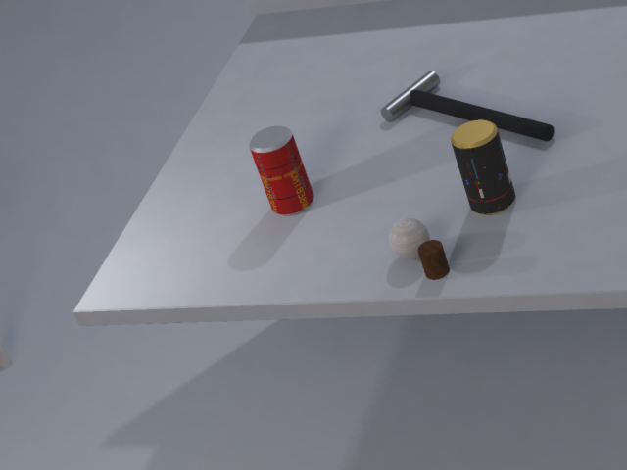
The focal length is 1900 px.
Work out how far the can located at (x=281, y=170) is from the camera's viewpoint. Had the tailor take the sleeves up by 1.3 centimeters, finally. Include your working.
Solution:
True size ≈ 6.3 cm
Edge pixels: (261, 178), (302, 163)
Apparent size = sqrt((302 - 261)^2 + (178 - 163)^2) = 44 px
Distance from the camera = focal length * true size / apparent size = 1900 * 6.3 / 44 = 272.0 cm
